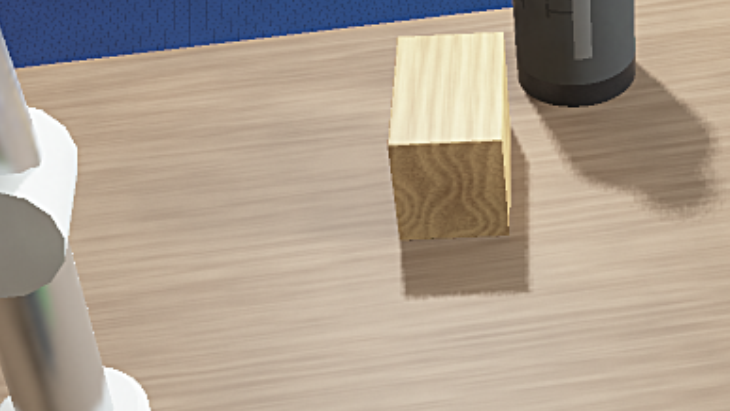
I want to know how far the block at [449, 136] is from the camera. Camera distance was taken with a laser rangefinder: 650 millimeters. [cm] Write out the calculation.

Depth ≈ 65.0 cm (from the question)
Answer: 65.0 cm
